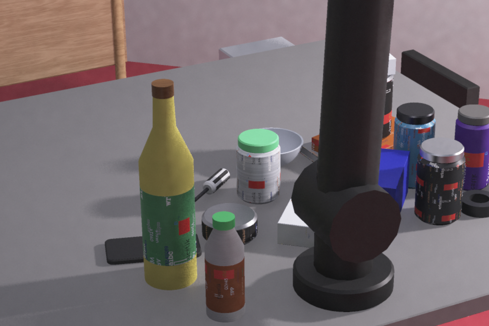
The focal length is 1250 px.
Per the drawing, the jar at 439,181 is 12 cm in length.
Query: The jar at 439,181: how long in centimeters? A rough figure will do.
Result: 12 cm
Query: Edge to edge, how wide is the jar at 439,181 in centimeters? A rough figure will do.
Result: ~6 cm
